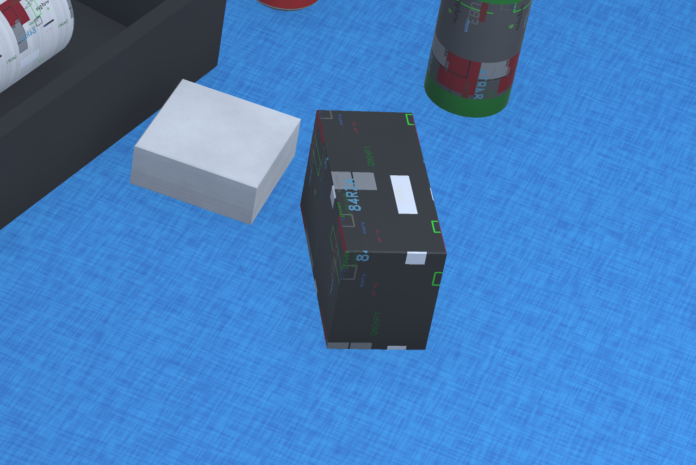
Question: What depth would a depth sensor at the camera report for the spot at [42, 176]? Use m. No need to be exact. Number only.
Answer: 1.6

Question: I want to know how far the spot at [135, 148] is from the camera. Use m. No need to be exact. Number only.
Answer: 1.6

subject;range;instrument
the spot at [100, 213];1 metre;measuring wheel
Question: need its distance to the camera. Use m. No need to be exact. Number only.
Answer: 1

